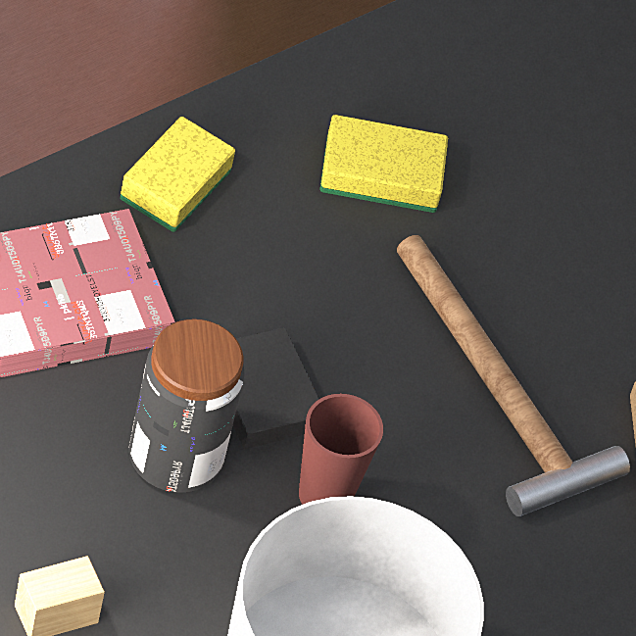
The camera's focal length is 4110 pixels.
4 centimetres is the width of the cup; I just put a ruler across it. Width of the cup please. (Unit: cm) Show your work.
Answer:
Physical size ~ 4.0 cm (given)
There's nothing to calculate: the width is 4.0 cm.
